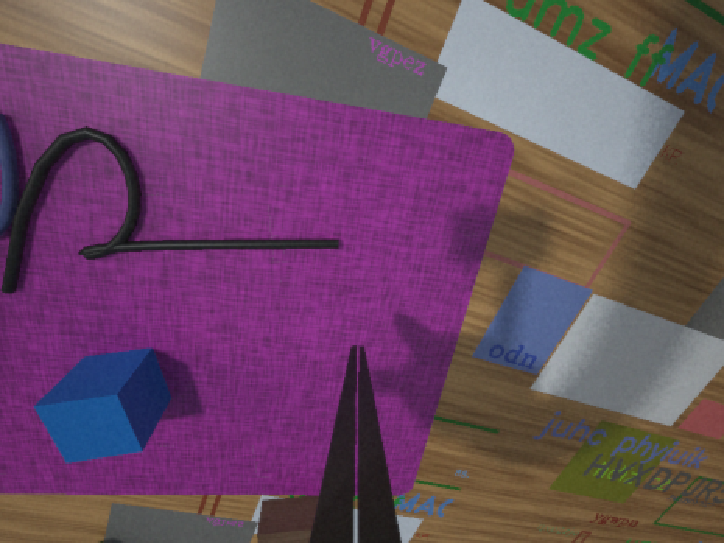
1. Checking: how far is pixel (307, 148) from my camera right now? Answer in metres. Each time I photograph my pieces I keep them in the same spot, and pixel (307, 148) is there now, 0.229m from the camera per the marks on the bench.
0.229m
